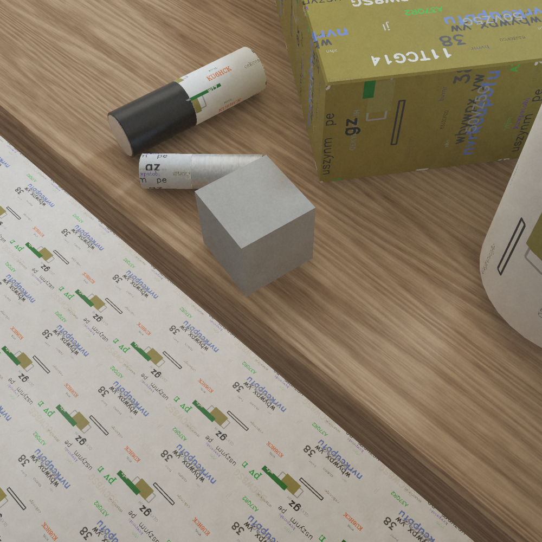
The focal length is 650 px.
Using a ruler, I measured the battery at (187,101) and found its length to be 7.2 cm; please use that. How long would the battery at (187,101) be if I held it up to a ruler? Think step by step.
Real span ≈ 7.2 cm (as stated)
There's nothing to calculate: the length is 7.2 cm.
